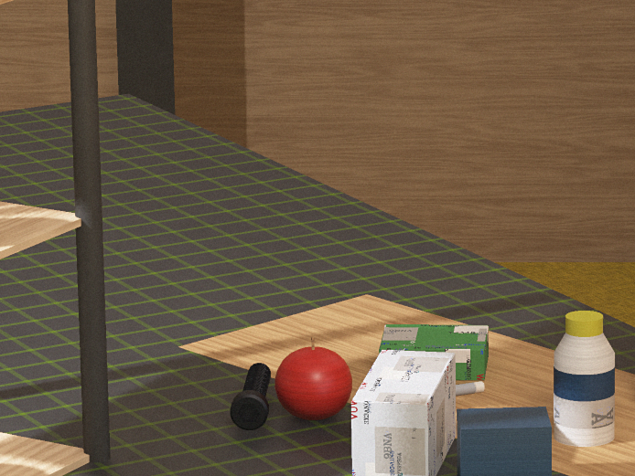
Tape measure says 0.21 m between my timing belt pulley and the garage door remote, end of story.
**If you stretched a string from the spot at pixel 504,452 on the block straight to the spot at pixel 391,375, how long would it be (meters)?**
0.13 m

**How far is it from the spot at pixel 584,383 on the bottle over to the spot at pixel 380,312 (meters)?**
0.41 m

